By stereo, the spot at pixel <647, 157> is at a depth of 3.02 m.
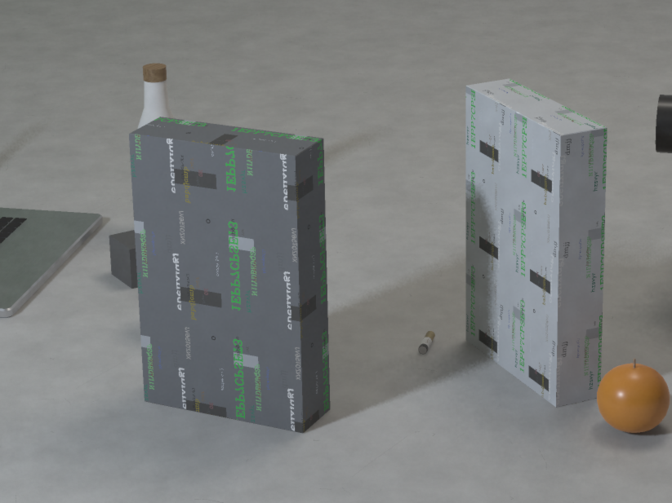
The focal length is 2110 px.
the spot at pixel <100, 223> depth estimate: 2.8 m
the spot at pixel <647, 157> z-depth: 3.02 m
